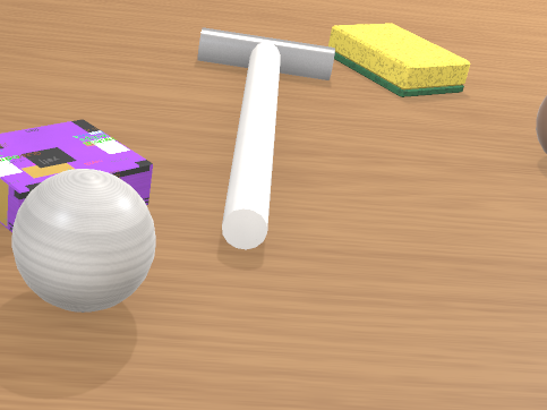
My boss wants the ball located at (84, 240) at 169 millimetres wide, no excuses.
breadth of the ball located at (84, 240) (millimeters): 64
